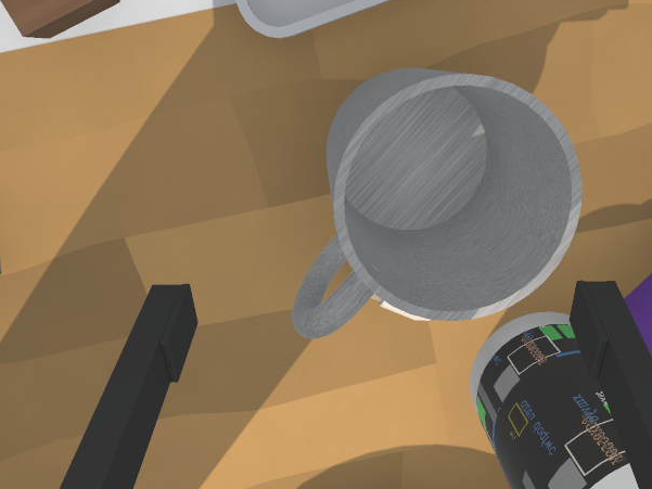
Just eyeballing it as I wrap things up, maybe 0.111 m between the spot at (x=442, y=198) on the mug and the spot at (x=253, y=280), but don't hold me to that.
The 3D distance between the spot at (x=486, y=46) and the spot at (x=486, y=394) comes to 0.148 m.
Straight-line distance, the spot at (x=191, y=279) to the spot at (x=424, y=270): 0.114 m.
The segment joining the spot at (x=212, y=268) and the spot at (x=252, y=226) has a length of 0.026 m.
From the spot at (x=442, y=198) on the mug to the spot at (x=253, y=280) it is 0.091 m.
